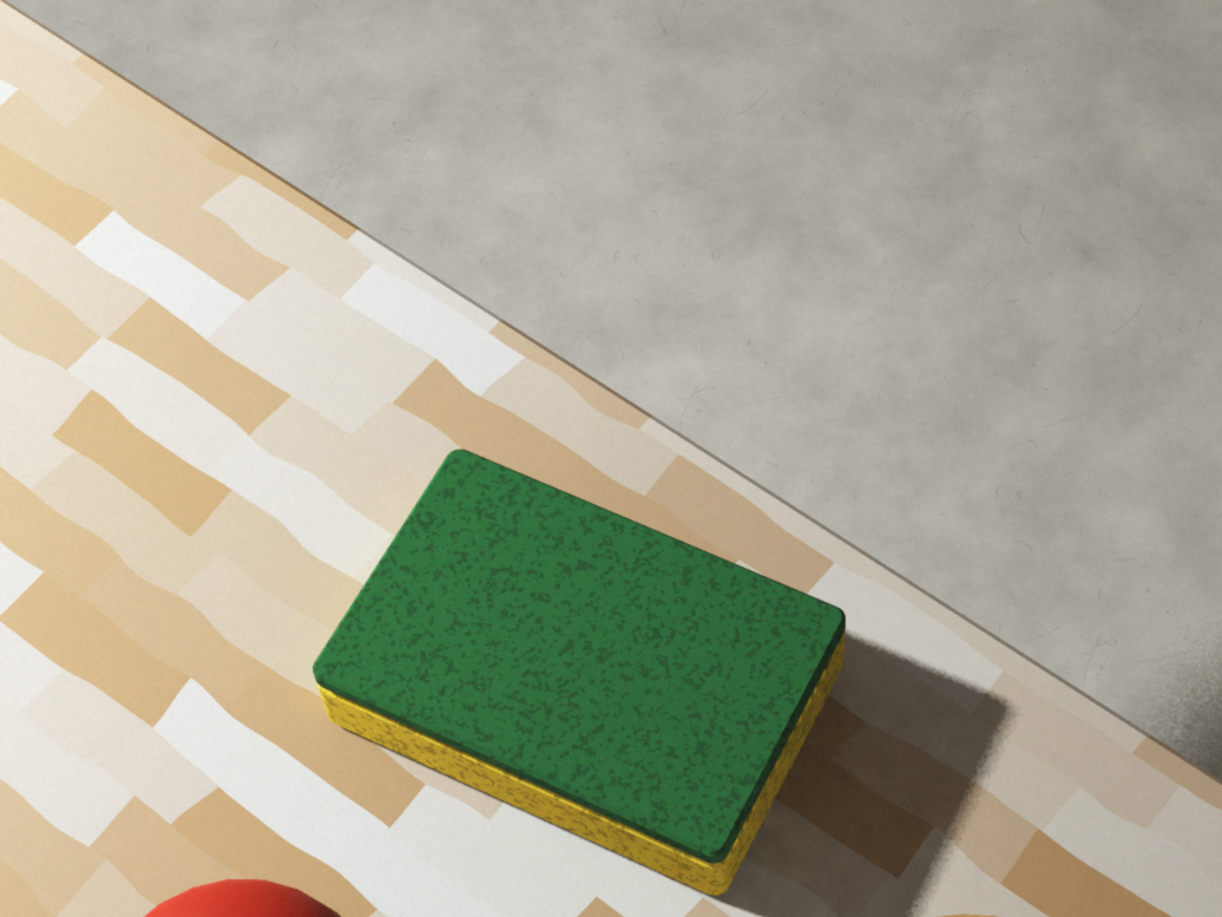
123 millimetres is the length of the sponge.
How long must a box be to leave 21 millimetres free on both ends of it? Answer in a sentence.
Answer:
That would be 165 millimetres.
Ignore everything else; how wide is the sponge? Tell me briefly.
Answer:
82 millimetres wide.
